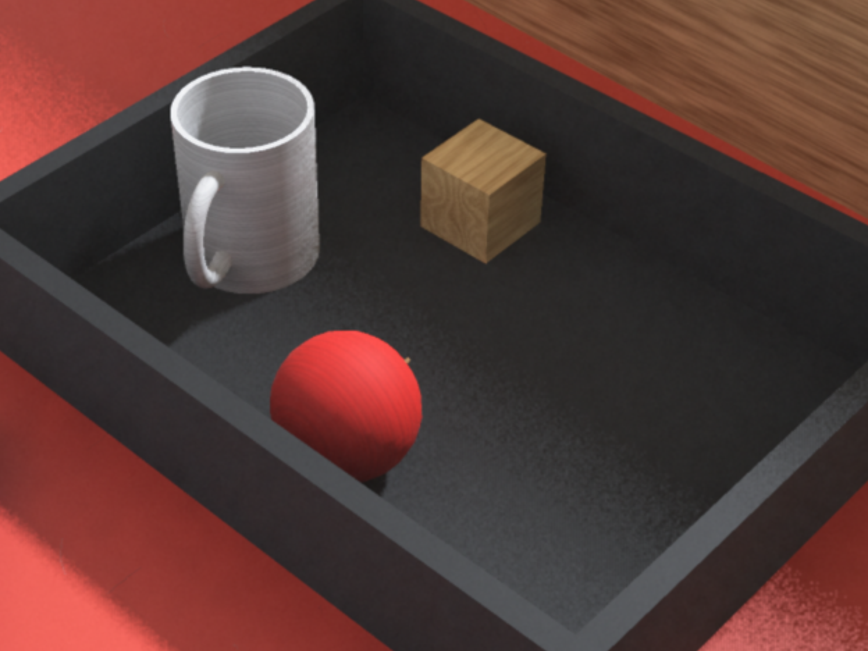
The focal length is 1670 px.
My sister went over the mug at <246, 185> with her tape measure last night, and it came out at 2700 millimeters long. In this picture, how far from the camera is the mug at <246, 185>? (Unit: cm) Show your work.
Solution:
2700 millimeters can't be right, so I'll go by the picture.
True span ≈ 11.6 cm
Edge pixels: (240, 68), (250, 292)
Apparent span = √((250 - 240)² + (292 - 68)²) = 224 px
Depth = focal length · true span / apparent span = 1670 · 11.6 / 224 = 86.5 cm
